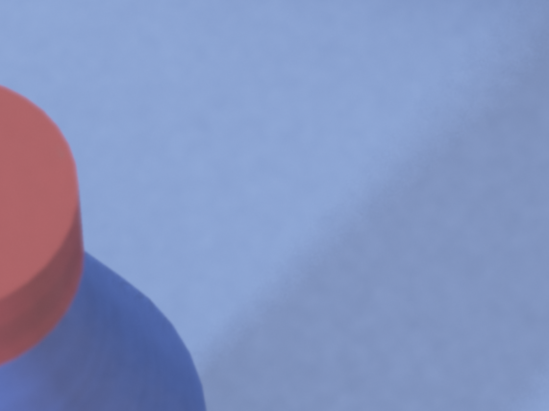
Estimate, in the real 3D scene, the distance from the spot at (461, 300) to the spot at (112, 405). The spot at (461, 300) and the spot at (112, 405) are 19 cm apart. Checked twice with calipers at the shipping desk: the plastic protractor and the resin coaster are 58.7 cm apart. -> 19 cm
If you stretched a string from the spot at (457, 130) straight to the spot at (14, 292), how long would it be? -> 24.6 cm
